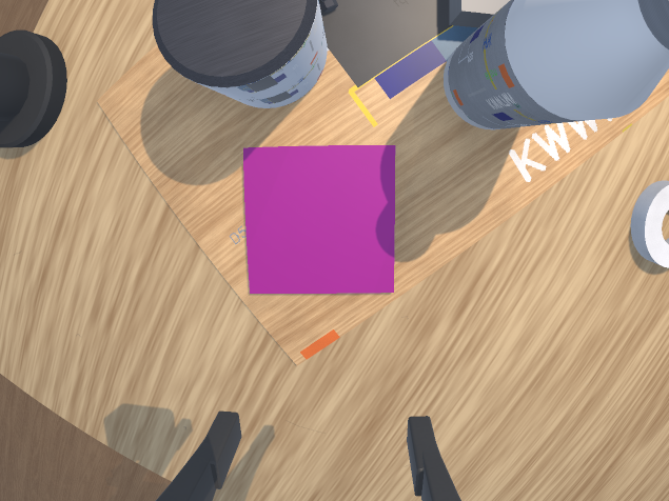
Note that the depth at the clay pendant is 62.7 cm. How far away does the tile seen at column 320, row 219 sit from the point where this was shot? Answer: Around 29.2 cm.
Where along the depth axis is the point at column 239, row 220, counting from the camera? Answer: 29.9 cm.
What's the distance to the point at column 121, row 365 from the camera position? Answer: Its depth is about 33 cm.
